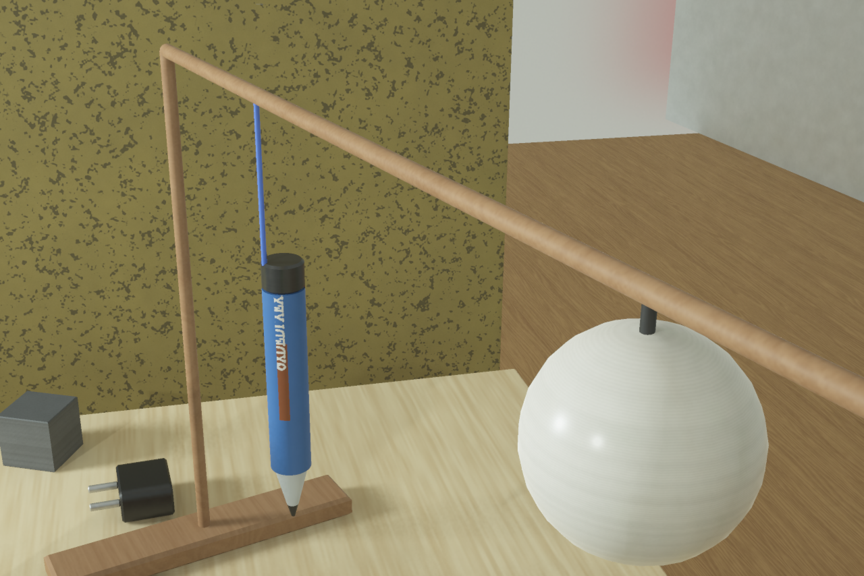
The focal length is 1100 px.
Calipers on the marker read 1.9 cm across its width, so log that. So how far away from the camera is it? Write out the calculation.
True span = 1.9 cm (given)
Opposite edges: (266, 385), (308, 383)
Span in the image = sqrt((308 - 266)^2 + (385 - 383)^2) = 42 px
Depth = focal length * true span / span in the image = 1100 * 1.9 / 42 = 49.8 cm
